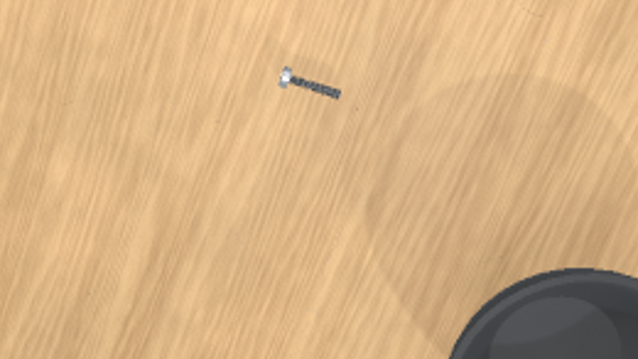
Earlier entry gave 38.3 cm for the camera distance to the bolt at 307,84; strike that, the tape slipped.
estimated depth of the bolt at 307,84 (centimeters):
30.9
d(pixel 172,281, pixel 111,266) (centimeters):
2.5
